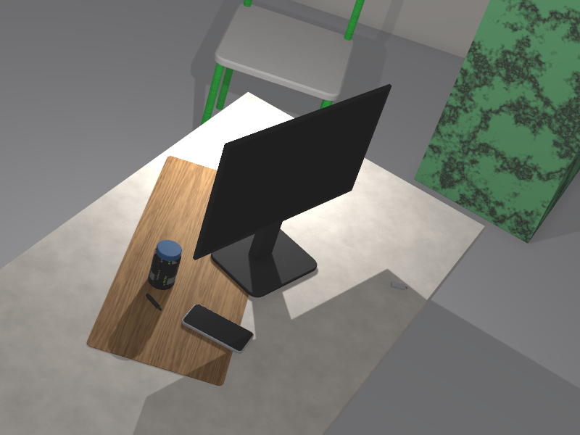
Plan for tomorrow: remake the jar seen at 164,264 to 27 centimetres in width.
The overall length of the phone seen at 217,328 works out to 15 centimetres.
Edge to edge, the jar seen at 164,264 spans 6 centimetres.
